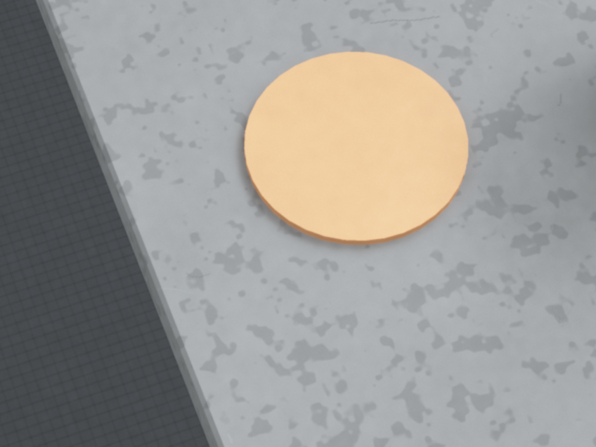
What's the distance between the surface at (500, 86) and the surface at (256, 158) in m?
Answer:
approx. 0.12 meters
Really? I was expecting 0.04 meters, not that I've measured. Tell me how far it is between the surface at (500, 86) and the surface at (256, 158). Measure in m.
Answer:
approx. 0.12 meters
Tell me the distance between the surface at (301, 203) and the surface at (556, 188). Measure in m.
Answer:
approx. 0.11 meters
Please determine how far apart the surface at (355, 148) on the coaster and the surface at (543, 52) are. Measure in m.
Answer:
approx. 0.1 meters
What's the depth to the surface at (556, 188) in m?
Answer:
approx. 0.85 meters
